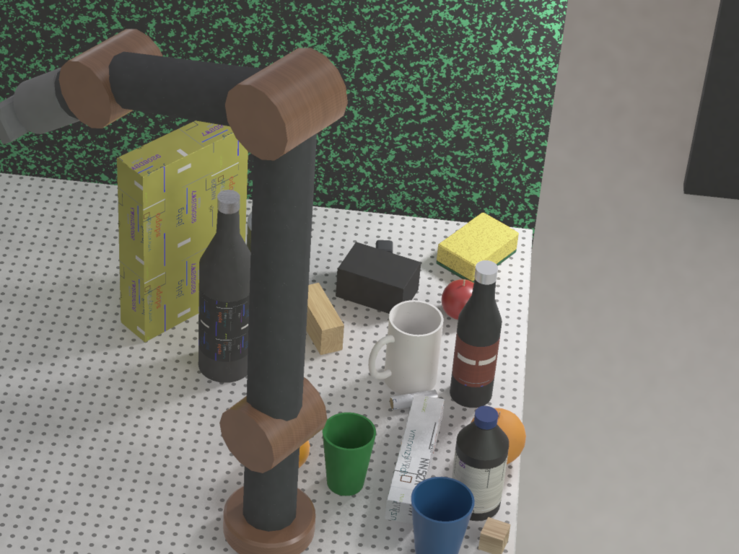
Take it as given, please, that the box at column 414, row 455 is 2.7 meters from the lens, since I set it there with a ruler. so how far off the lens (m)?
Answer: 2.7 m
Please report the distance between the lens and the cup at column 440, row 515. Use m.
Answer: approx. 2.63 m
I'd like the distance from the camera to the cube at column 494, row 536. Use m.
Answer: approx. 2.61 m
